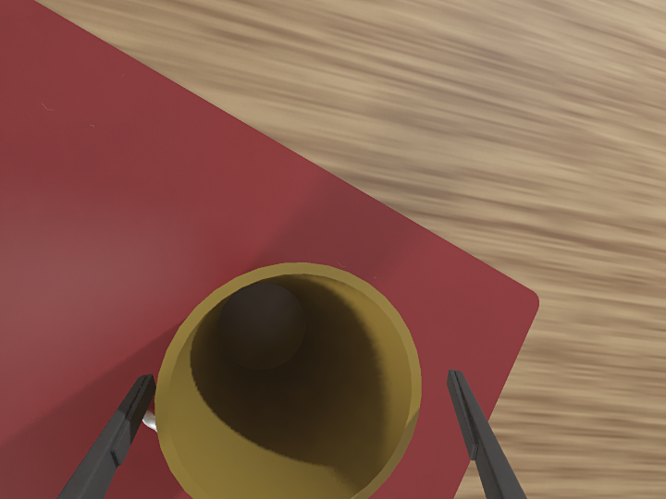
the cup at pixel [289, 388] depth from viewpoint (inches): 8
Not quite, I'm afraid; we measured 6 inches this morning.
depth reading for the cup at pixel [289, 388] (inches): 6
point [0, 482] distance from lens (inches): 6
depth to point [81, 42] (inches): 6
